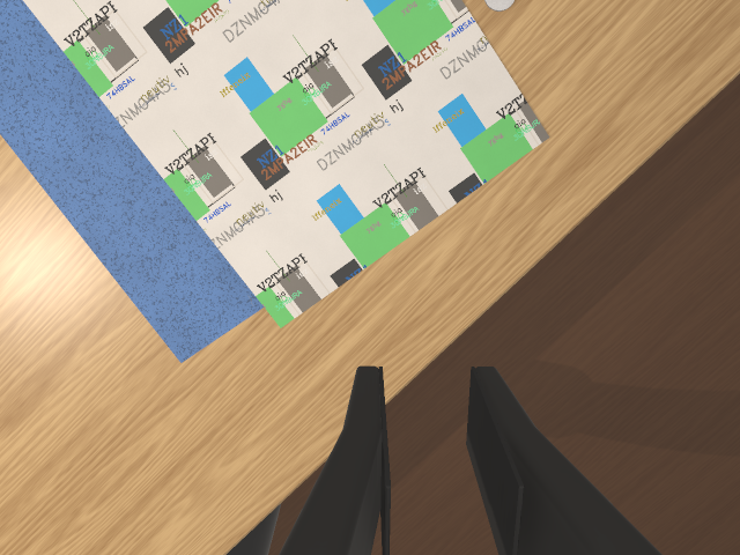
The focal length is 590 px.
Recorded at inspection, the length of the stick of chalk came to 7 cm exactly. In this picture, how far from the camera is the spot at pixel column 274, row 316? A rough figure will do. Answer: Approx. 39 cm
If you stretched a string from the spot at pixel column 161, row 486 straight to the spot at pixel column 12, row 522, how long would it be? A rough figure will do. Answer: Approx. 11 cm
